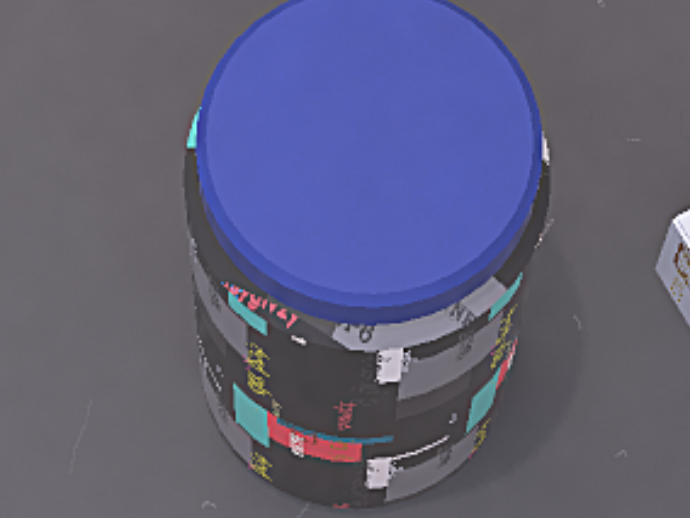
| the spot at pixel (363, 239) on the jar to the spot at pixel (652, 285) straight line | 17 centimeters |
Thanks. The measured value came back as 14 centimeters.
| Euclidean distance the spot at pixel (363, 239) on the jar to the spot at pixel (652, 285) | 14 centimeters |
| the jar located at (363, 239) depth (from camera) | 47 centimeters |
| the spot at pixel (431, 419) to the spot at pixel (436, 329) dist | 5 centimeters |
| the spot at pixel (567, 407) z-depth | 59 centimeters |
